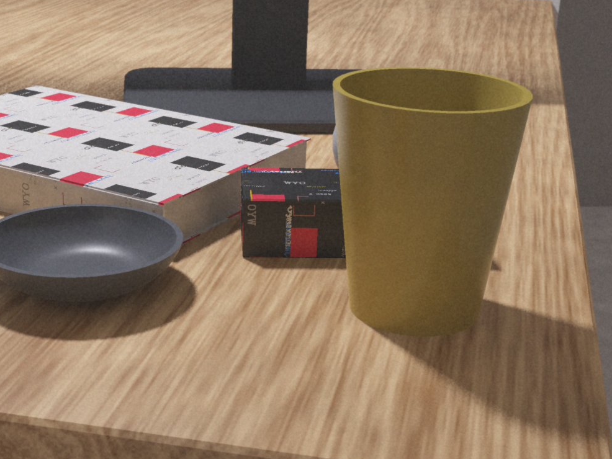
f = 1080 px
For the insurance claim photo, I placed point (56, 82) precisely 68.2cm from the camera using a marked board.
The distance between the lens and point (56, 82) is 68.2cm.
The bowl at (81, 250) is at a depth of 40.9cm.
